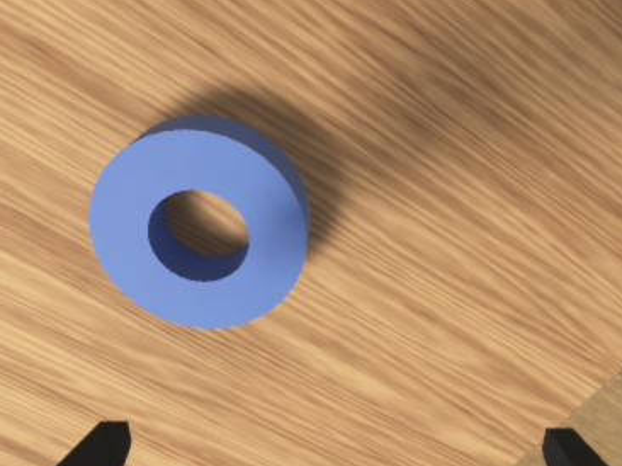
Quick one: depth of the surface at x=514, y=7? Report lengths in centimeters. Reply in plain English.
I'd estimate 16.8 centimeters.

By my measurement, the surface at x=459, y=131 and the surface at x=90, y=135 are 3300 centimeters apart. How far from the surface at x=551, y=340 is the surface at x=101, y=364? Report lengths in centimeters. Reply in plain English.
Roughly 17.7 centimeters.

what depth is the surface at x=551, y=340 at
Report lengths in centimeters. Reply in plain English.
Roughly 21.4 centimeters.

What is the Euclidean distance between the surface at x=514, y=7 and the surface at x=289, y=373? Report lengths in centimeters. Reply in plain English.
About 15.1 centimeters, straight-line.

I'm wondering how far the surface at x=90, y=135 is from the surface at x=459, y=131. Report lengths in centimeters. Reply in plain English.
I think there's been a mix-up: it looks like 11.9 centimeters, not 3300 centimeters.

